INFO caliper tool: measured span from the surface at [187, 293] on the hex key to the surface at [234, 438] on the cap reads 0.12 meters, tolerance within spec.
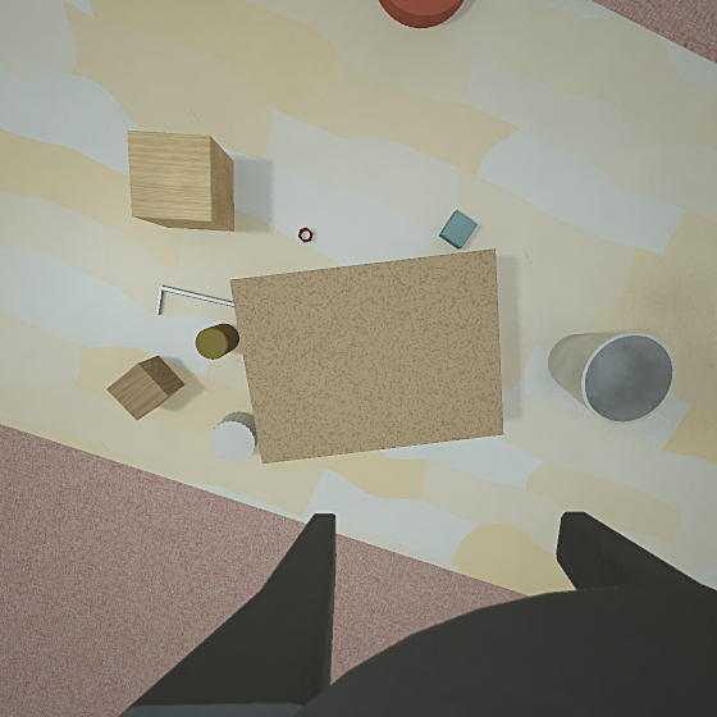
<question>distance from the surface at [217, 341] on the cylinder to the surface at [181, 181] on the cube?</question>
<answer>0.107 meters</answer>
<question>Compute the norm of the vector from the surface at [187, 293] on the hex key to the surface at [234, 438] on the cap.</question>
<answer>0.12 meters</answer>
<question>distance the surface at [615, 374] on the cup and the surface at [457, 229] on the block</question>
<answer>0.172 meters</answer>
